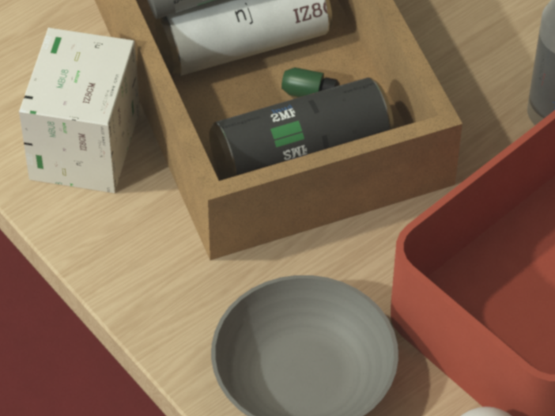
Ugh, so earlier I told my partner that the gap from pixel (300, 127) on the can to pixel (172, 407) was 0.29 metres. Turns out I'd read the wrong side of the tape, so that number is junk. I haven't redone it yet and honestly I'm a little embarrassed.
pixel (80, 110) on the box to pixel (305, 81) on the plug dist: 0.19 metres
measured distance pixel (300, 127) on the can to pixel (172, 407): 0.24 metres
